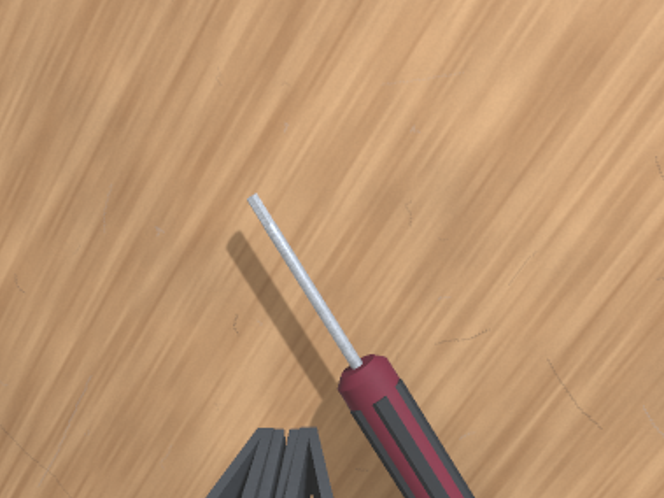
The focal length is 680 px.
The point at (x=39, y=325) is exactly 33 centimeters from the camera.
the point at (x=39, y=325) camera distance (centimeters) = 33
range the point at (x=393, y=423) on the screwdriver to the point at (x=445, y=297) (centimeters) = 5.5
